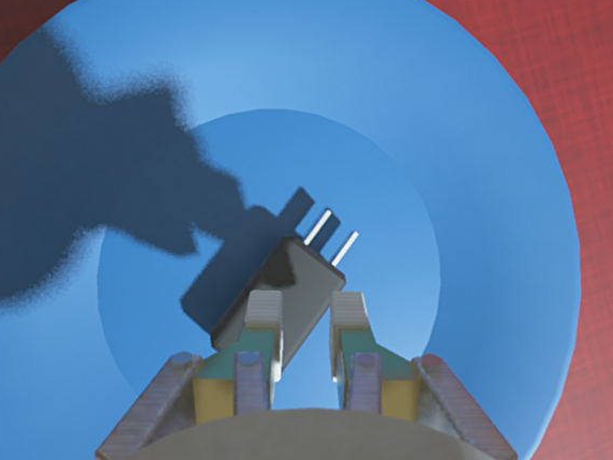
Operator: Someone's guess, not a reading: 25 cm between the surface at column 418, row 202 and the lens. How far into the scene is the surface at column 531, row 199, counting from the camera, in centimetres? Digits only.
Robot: 18.5
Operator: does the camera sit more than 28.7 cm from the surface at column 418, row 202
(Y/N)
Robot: N
